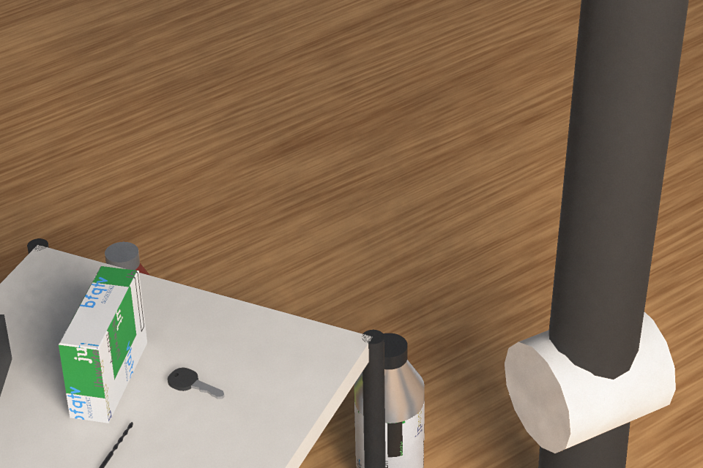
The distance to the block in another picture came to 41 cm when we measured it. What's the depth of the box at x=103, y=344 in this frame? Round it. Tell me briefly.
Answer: Looks like 121 cm.
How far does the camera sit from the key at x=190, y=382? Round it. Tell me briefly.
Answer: Maybe 127 cm.
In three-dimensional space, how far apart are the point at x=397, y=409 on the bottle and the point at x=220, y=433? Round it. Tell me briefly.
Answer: Roughly 22 cm.
